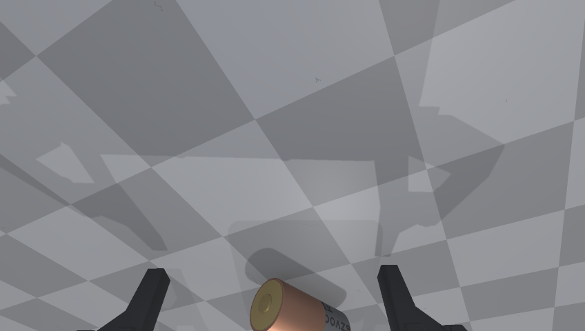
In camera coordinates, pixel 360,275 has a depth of 6 in.
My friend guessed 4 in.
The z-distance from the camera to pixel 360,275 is 6 in.
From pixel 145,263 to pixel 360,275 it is 4 in.
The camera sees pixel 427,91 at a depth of 3 in.
